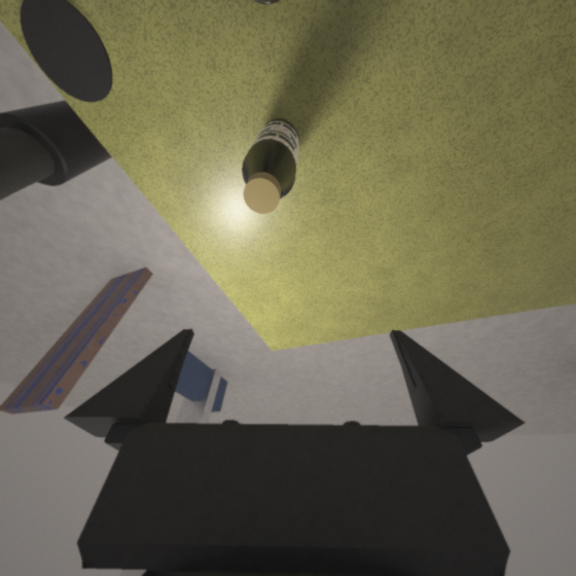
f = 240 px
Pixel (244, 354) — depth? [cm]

212.3 cm.

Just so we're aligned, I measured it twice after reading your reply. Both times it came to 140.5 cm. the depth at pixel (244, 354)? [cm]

140.5 cm.

